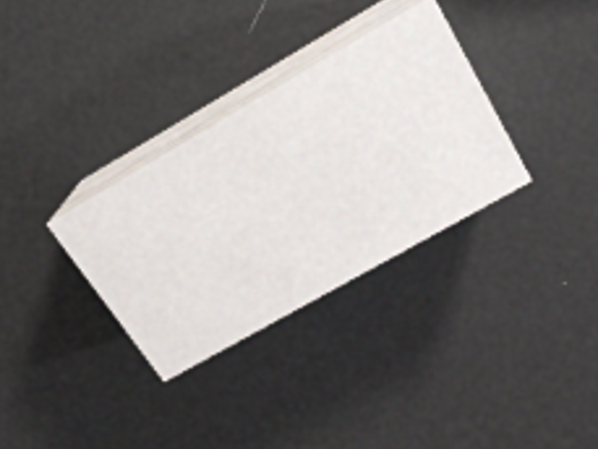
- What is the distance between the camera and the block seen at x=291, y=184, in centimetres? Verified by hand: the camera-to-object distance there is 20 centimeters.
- Depth: 20 centimeters.
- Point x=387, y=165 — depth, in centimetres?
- 19.8 centimeters.
